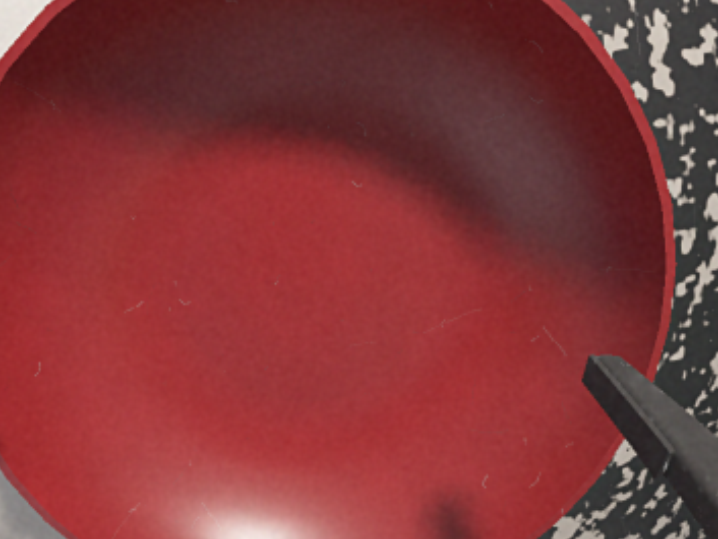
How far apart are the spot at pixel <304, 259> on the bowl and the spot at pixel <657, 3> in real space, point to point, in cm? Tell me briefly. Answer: Estimated: 13.3 cm.
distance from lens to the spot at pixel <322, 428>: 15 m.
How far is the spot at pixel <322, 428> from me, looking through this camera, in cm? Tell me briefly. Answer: 15 m can't be right. It looks like about 15 cm.
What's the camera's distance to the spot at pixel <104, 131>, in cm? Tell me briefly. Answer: Around 11.2 cm.
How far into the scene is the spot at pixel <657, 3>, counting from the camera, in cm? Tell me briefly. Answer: Its depth is about 13.8 cm.
